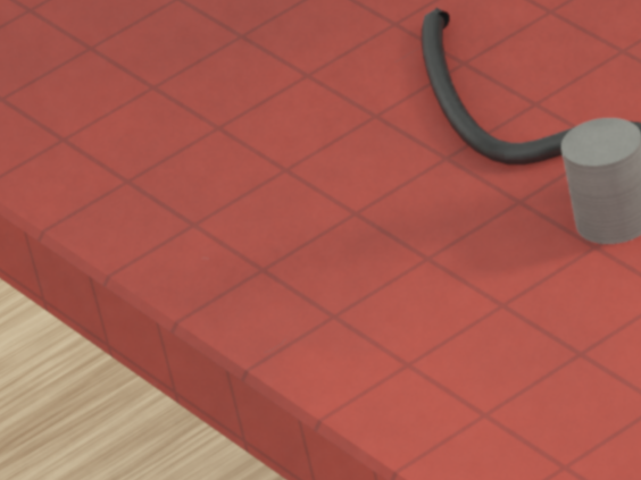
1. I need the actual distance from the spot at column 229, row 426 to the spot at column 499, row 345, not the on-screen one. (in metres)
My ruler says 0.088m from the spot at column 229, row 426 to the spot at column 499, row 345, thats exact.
0.088m
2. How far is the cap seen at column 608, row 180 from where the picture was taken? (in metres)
roughly 1.312m
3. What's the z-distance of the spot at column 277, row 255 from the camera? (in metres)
roughly 1.351m
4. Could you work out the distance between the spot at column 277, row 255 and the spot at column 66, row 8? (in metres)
roughly 0.166m
